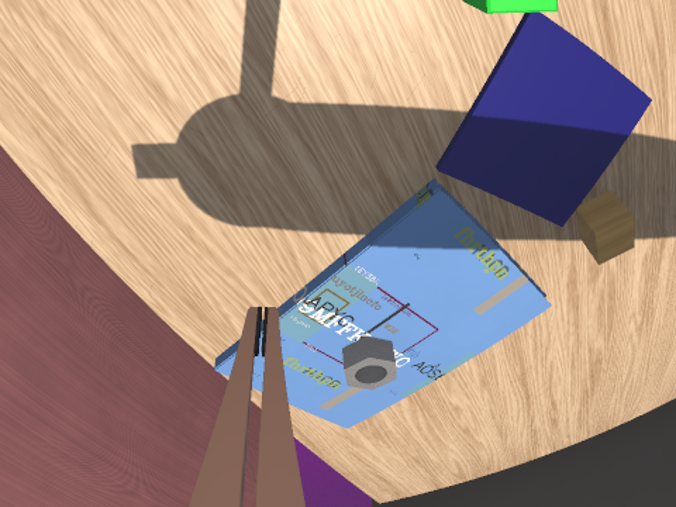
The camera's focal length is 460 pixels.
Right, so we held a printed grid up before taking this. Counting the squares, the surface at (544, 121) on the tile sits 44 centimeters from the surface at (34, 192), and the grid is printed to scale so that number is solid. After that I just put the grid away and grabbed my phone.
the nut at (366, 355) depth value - 25.6 centimeters
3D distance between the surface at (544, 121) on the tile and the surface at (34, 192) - 44 centimeters
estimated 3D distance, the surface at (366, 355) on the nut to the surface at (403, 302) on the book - 3.7 centimeters
